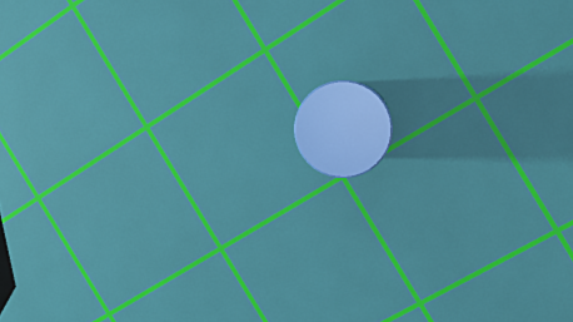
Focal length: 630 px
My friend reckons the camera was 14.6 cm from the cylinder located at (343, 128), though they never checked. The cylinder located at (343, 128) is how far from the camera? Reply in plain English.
Maybe 15.6 cm.
